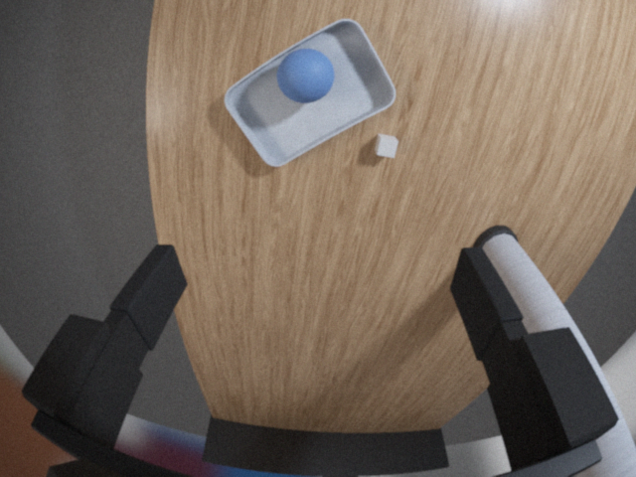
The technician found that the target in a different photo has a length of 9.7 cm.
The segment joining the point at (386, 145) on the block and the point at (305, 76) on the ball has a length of 14.2 cm.
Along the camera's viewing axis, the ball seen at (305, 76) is 27.8 cm out.
